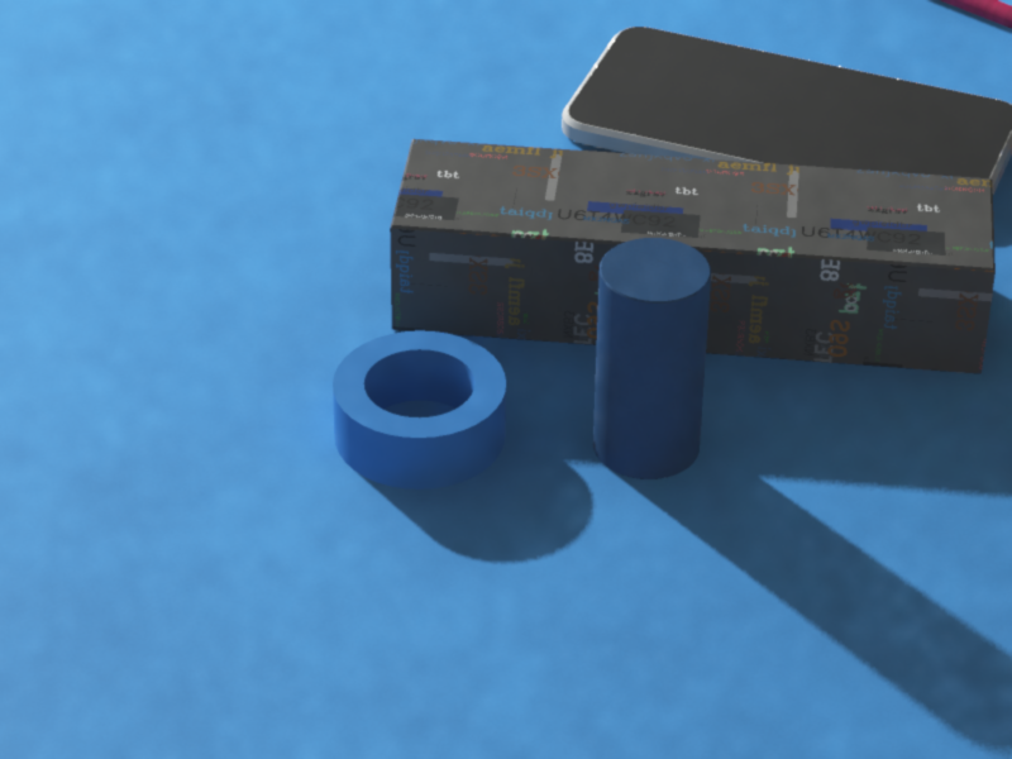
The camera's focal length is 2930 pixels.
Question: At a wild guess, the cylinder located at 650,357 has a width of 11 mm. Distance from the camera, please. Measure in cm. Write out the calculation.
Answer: Physical size ≈ 3.1 cm
Edge pixels: (596, 356), (704, 360)
Size in pixels = √((704 − 596)² + (360 − 356)²) = 108 px
Depth = focal length × physical size ÷ size in pixels = 2930 × 3.1 ÷ 108 = 84.1 cm
